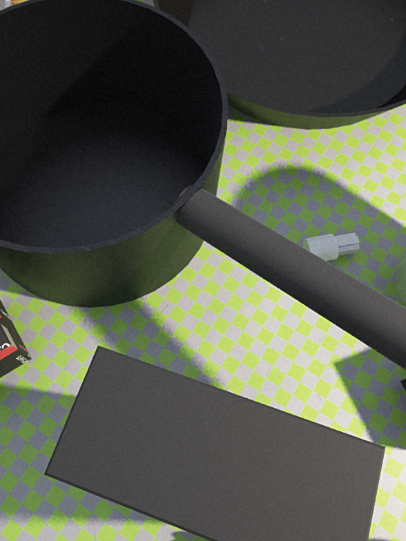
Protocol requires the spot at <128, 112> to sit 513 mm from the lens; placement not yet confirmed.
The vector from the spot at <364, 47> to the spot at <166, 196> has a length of 205 mm.
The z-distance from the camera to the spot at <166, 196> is 351 mm.
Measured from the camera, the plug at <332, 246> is 330 mm away.
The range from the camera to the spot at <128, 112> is 376 mm.
